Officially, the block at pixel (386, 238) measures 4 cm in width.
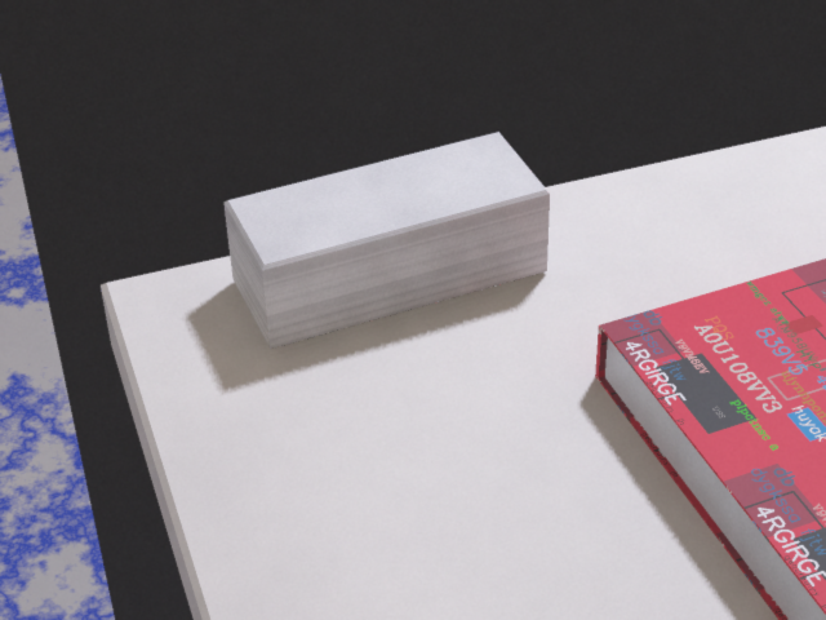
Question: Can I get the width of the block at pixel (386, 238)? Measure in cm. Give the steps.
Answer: Actual size = 4.0 cm (from the question)
There's nothing to calculate: the width is 4.0 cm.
